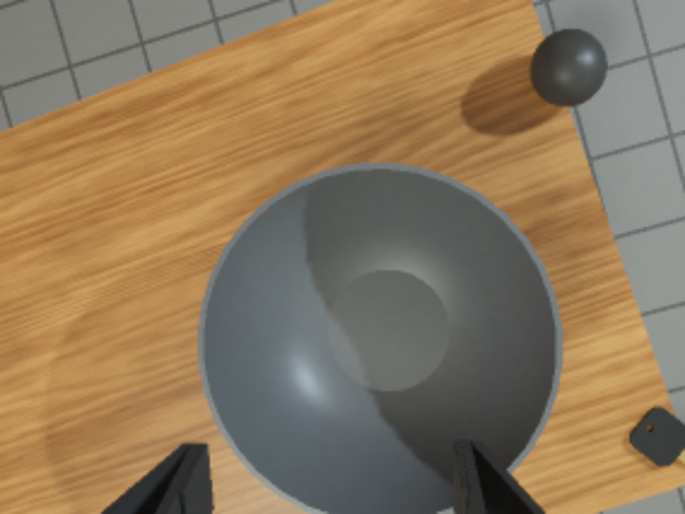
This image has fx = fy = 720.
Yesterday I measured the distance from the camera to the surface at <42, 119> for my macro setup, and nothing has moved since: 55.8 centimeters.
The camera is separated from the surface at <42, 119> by 55.8 centimeters.
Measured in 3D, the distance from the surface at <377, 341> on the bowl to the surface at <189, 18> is 27.3 centimeters.
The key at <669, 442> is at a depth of 49 centimeters.
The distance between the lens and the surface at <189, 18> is 54.2 centimeters.
